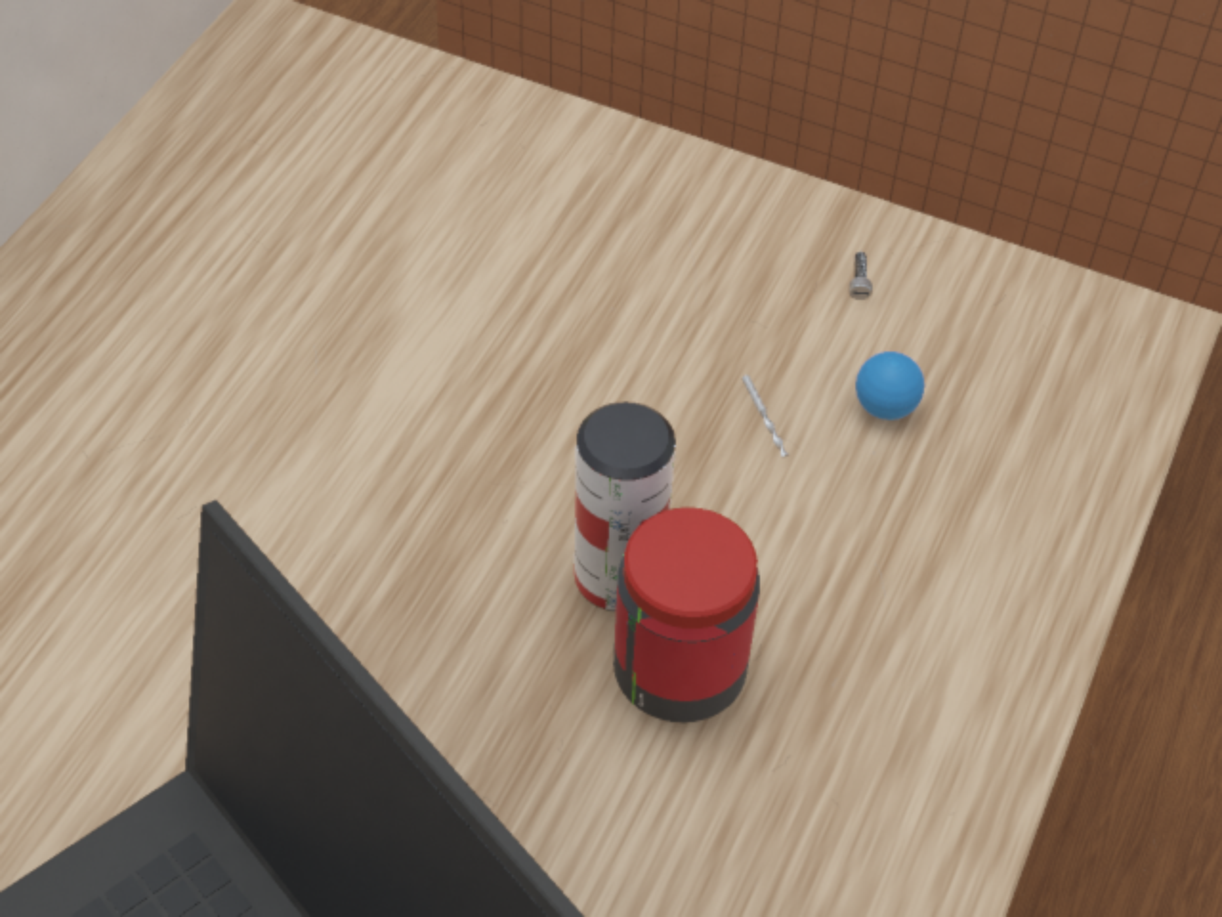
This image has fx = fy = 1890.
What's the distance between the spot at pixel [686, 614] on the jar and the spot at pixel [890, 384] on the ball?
10.4in.

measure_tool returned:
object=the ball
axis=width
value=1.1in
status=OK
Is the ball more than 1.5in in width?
Nope.

